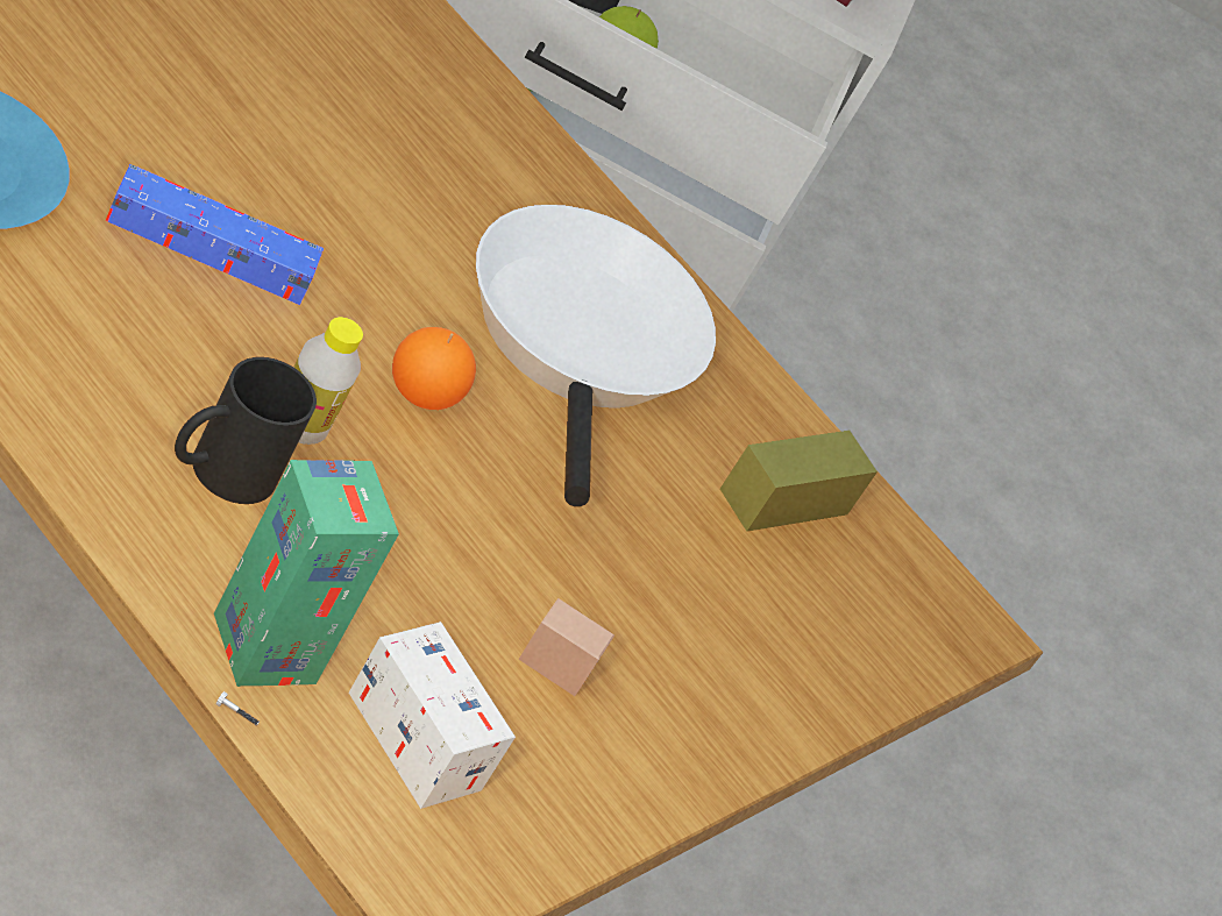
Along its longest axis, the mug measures 0.12 m.
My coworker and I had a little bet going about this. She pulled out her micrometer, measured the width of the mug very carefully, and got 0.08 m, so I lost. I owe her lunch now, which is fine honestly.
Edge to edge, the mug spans 0.08 m.
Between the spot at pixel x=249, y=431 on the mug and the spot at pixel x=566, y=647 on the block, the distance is 0.31 m.
